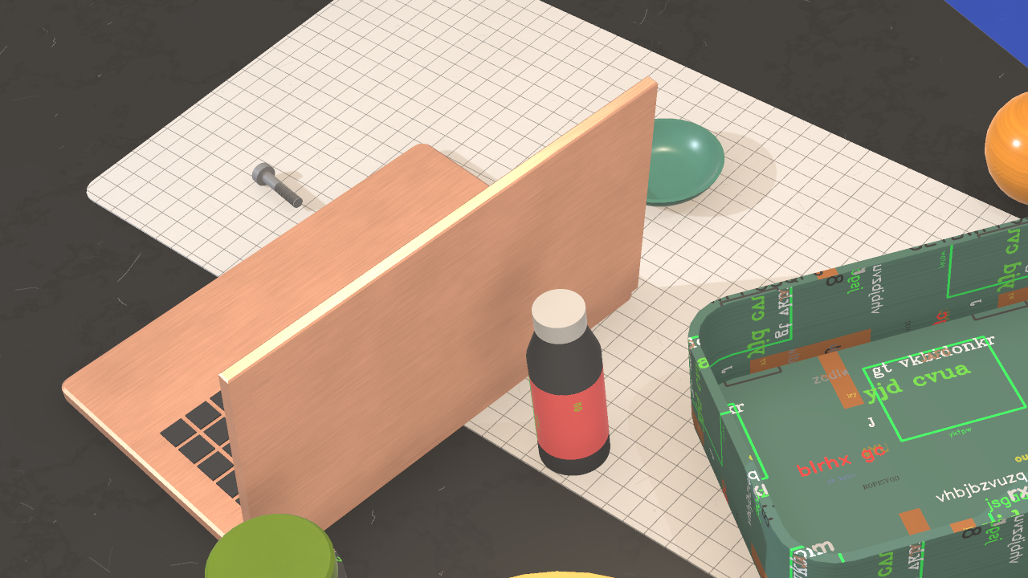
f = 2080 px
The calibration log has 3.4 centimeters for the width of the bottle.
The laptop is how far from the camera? 90.2 centimeters.
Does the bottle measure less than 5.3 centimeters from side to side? Yes.
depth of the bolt 114.8 centimeters.
